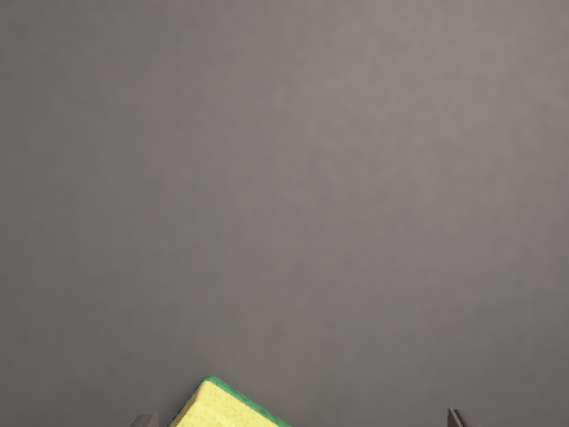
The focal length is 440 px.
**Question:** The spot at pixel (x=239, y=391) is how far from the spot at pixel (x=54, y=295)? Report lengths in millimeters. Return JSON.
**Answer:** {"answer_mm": 111}

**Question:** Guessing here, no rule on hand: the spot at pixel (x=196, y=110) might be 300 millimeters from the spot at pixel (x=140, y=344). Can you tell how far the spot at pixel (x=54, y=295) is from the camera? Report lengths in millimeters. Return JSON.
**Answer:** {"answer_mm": 237}

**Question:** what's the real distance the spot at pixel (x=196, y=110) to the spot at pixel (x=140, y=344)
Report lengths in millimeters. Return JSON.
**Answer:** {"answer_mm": 128}

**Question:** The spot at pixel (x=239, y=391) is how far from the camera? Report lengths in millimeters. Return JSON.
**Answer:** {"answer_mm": 243}

